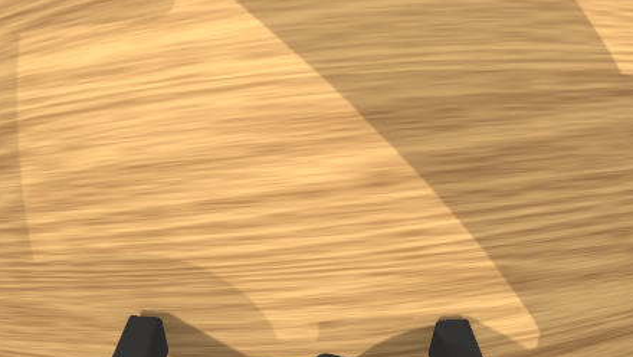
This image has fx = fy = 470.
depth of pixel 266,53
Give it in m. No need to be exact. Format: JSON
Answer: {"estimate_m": 0.11}
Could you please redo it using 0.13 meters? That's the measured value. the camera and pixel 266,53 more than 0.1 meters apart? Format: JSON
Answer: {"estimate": true}
